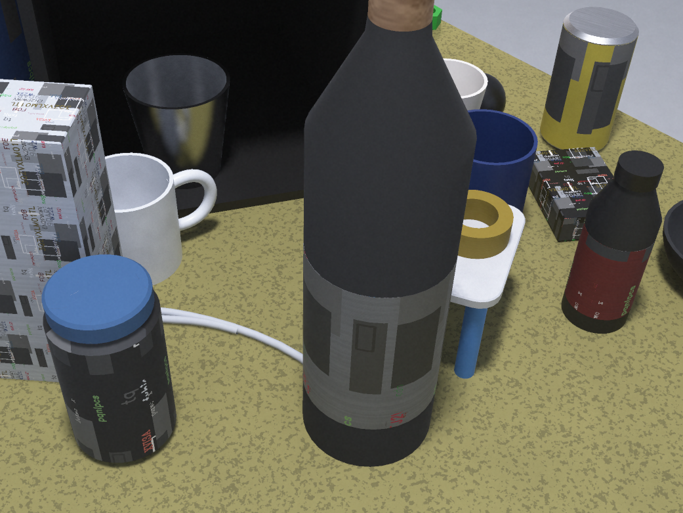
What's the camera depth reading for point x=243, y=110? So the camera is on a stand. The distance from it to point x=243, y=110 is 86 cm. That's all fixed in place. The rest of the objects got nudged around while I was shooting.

86 cm

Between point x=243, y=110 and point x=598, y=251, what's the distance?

39 cm

